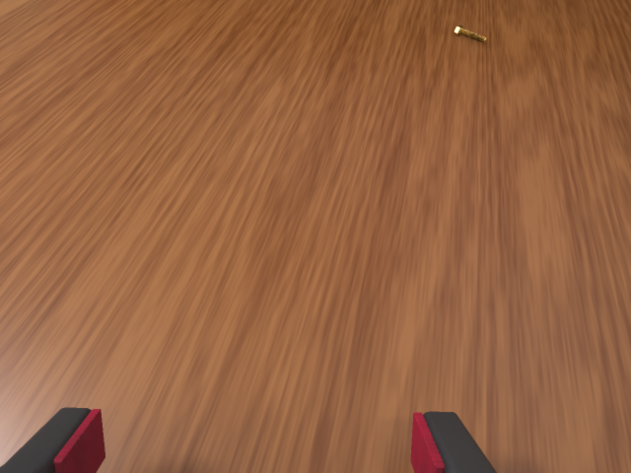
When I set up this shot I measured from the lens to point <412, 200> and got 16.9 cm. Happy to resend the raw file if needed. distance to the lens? 16.9 cm
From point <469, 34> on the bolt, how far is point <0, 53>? 26.8 cm
